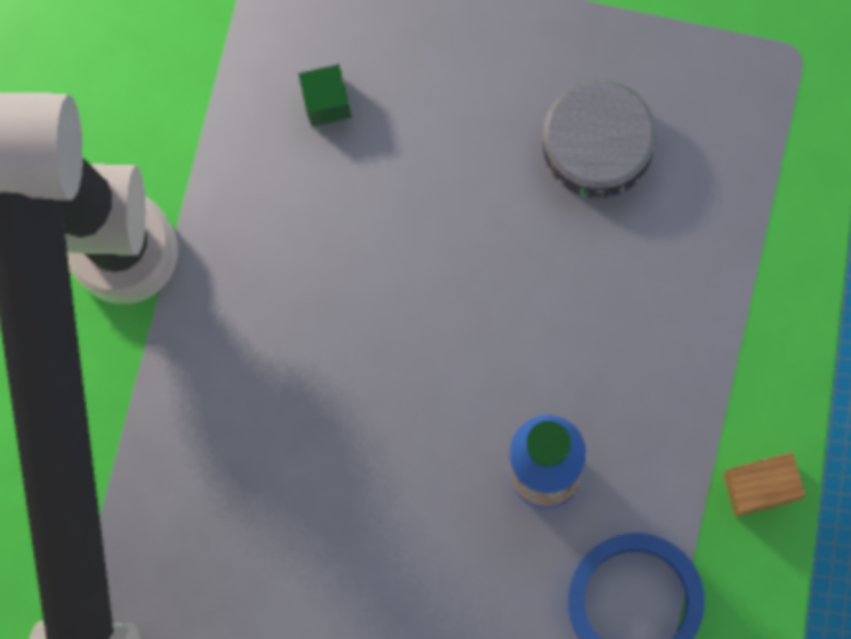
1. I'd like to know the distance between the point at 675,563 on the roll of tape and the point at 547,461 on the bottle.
0.17 m
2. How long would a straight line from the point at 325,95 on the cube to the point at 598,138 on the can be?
0.21 m
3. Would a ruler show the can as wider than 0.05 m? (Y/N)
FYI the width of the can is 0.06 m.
Y
